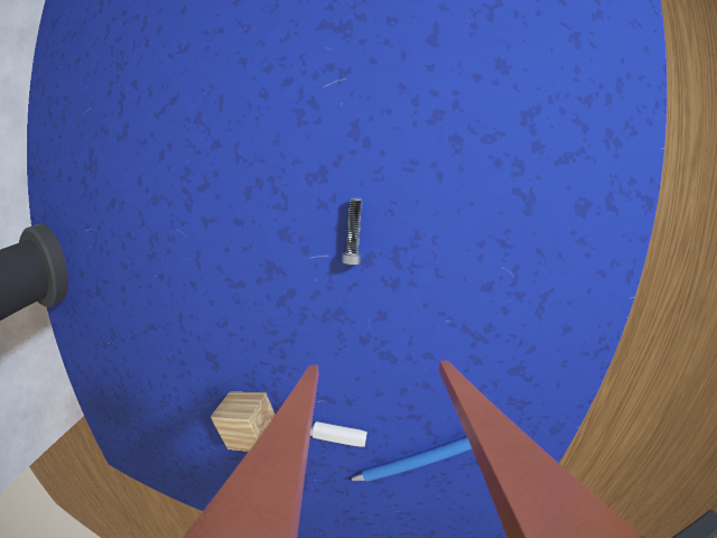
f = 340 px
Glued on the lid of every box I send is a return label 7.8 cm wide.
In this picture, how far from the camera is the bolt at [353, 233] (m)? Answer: 0.193
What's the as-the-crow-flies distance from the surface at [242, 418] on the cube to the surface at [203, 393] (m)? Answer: 0.071
